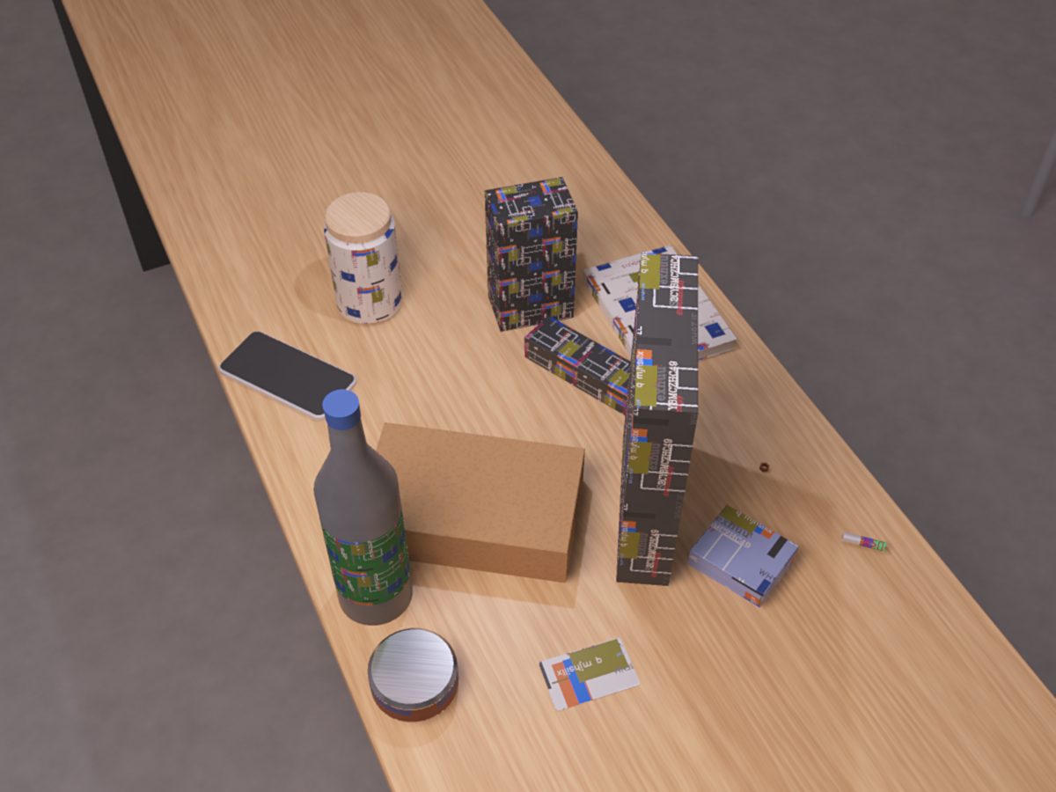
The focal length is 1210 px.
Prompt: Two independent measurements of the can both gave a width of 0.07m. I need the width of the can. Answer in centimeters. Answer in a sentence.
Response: The can measures 7 cm across.

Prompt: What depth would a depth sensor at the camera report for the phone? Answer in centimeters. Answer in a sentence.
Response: The distance from the camera to the phone is 117.5 cm.

